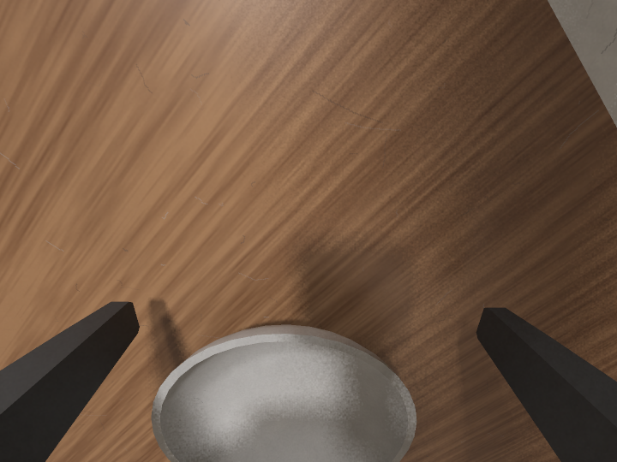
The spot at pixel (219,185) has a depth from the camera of 84mm.
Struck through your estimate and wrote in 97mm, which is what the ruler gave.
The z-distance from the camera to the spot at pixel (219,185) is 97mm.
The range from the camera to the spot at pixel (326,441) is 140mm.
